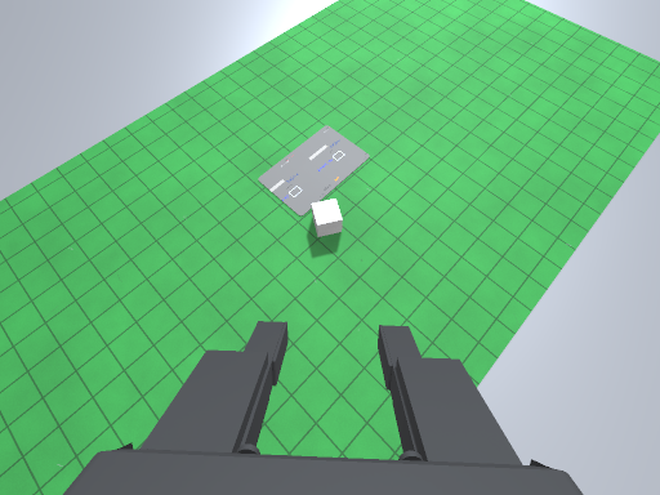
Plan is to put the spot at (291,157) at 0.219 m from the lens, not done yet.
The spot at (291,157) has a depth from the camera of 0.276 m.
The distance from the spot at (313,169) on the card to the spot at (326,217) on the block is 0.062 m.
